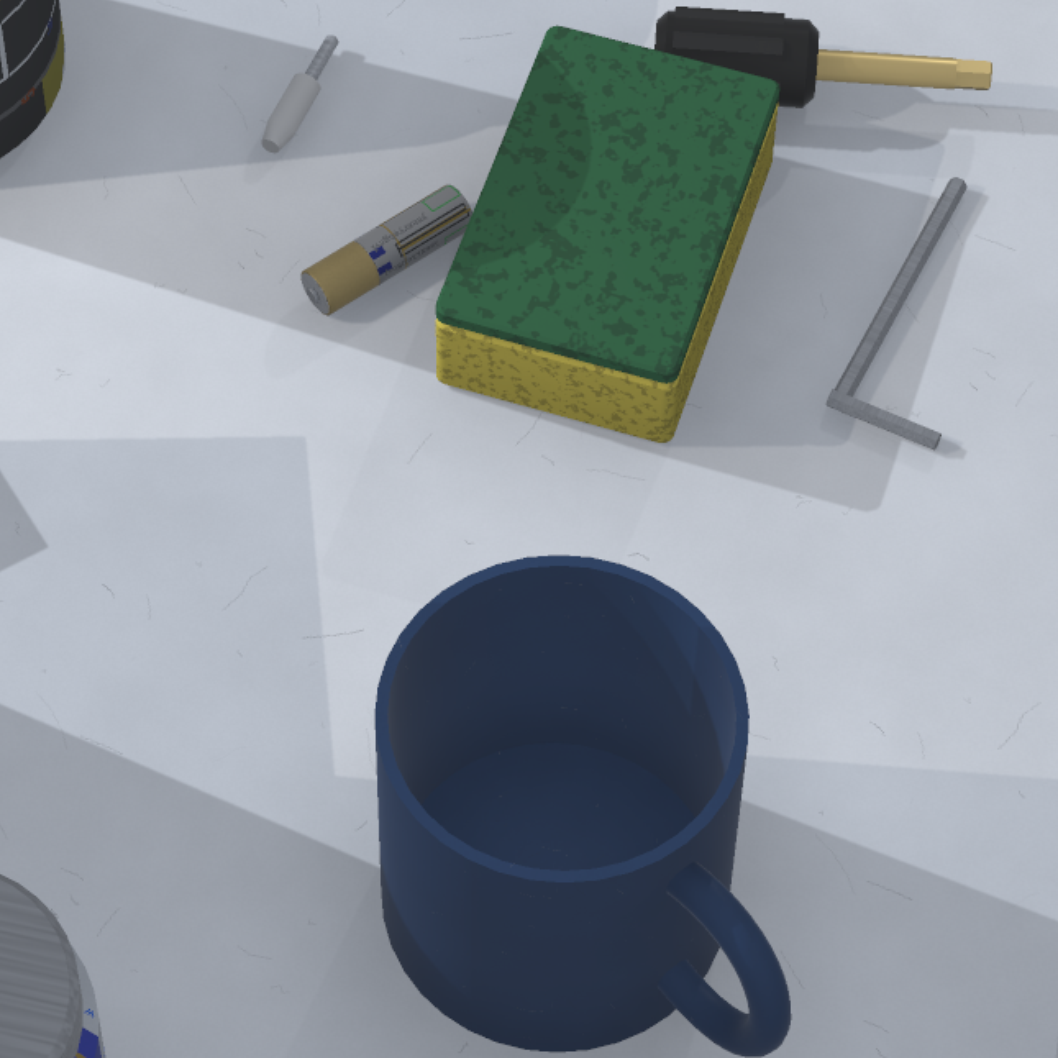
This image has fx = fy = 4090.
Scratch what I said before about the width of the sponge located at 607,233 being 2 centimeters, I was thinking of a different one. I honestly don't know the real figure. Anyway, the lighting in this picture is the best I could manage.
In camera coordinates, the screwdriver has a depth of 115 centimeters.
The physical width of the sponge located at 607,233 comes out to 7 centimeters.
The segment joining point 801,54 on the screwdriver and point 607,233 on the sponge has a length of 9 centimeters.
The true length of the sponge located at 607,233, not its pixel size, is 11 centimeters.
